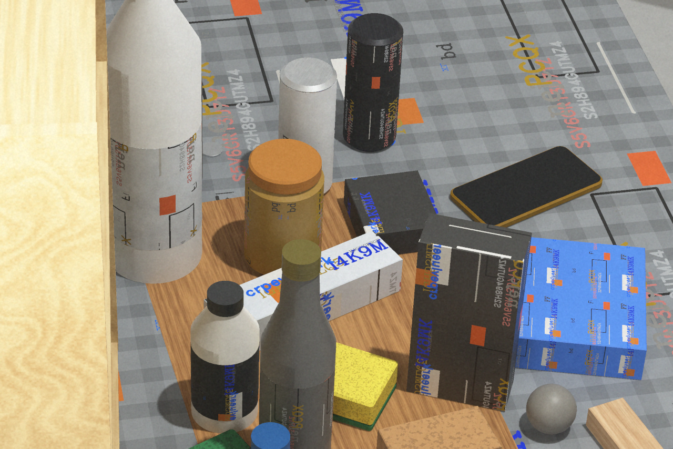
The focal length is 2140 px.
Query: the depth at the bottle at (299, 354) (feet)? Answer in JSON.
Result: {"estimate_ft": 5.5}
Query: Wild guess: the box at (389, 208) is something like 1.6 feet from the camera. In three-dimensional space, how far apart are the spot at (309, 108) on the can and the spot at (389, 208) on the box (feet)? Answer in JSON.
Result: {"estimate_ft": 0.4}
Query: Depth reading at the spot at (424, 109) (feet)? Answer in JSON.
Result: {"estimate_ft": 7.1}
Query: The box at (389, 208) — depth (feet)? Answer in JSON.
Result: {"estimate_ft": 6.5}
